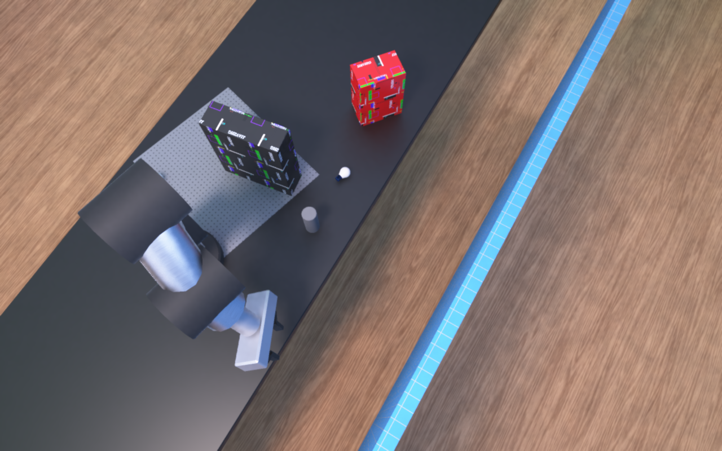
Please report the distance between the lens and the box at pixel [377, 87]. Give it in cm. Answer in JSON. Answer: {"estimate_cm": 115.8}
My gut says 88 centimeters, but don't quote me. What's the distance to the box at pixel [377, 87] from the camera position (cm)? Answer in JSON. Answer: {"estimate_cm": 115.8}
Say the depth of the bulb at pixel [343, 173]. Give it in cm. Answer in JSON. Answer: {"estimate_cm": 122.2}
